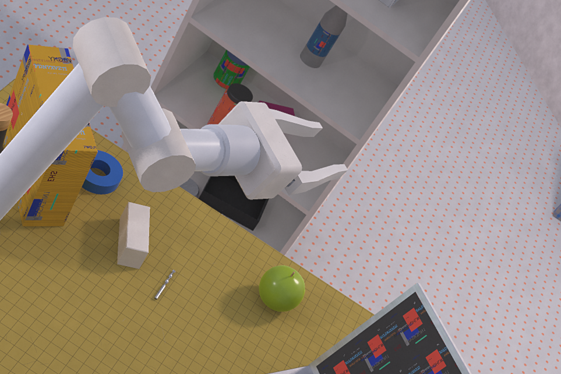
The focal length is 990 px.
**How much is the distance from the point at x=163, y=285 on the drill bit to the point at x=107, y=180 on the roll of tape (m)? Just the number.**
0.19

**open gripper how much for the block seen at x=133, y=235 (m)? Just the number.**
0.04

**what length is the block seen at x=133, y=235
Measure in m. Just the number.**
0.09

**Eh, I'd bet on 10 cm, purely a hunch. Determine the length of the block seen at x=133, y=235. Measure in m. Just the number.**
0.09

